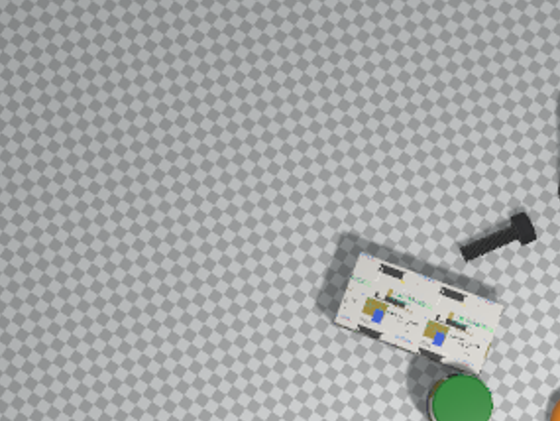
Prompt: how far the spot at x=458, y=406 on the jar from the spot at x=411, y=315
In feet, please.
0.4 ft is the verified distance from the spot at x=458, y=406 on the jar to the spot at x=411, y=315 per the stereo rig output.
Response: 0.4 ft

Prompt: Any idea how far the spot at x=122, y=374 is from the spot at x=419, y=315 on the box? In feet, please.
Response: Around 1.1 ft

